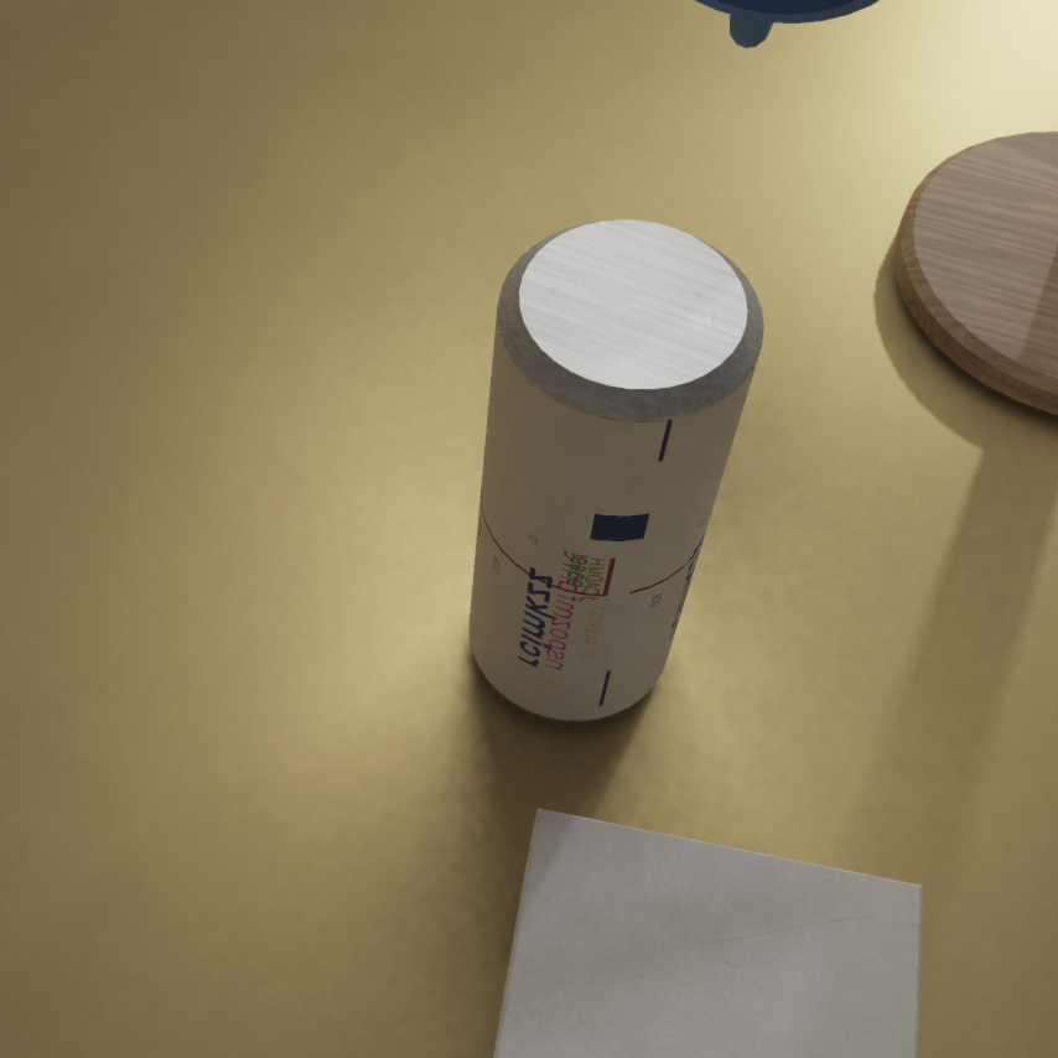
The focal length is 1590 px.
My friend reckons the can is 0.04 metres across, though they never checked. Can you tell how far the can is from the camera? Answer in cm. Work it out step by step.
True size ≈ 5.1 cm
Endpoints: (485, 435), (713, 504)
Size in the image = √((713 - 485)² + (504 - 435)²) = 238 px
Distance = focal length · true size / size in the image = 1590 · 5.1 / 238 = 34.1 cm
